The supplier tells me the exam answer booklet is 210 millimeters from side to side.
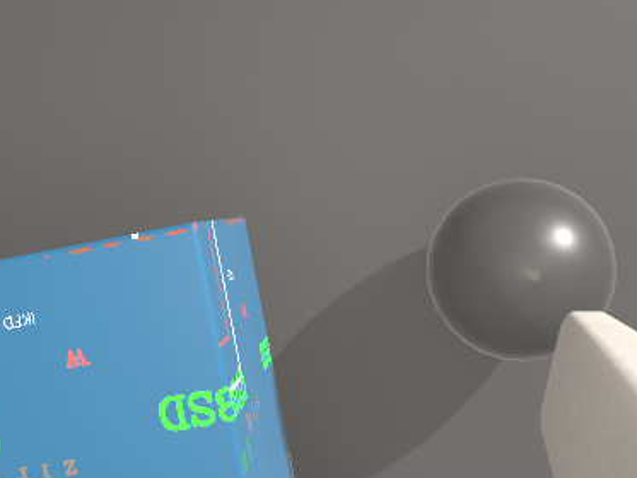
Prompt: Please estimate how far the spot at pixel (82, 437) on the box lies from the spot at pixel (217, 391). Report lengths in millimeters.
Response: 26

